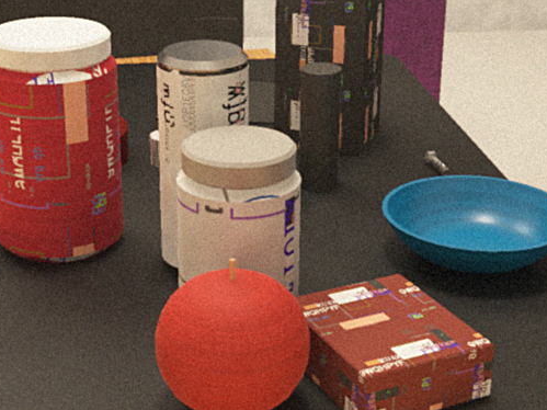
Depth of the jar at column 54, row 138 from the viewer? 69.9 cm
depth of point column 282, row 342 55 cm
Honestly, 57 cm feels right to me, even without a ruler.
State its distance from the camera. 55 cm
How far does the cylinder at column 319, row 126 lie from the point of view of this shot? 82.5 cm
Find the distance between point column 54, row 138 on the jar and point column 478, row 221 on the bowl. 28.1 cm
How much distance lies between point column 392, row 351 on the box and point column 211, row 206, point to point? 12.2 cm
